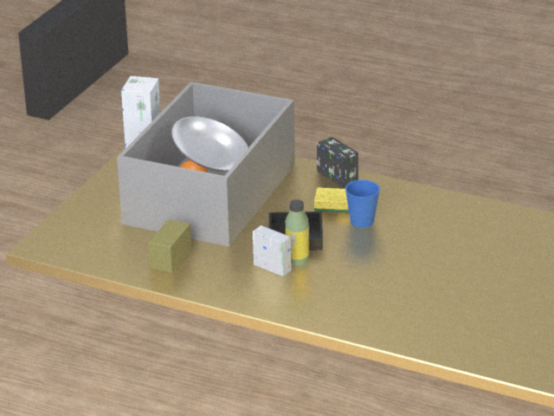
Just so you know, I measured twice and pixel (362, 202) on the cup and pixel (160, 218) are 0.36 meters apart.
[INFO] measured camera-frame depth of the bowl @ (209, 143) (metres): 3.28
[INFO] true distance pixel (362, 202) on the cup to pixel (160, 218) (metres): 0.36
